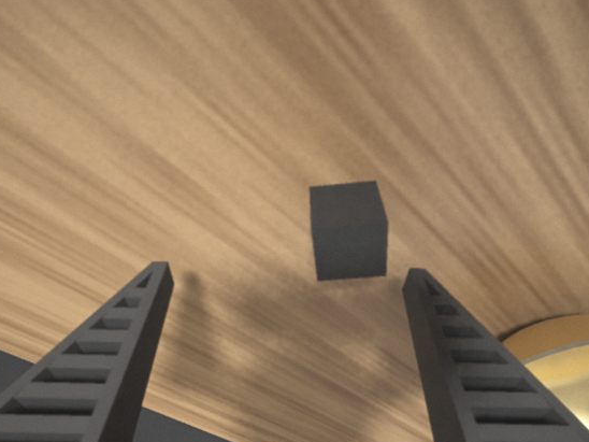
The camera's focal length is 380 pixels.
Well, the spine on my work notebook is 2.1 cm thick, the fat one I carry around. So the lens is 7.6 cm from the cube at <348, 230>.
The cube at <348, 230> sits 7.6 cm from the camera.
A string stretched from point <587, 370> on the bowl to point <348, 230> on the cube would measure 11.8 cm.
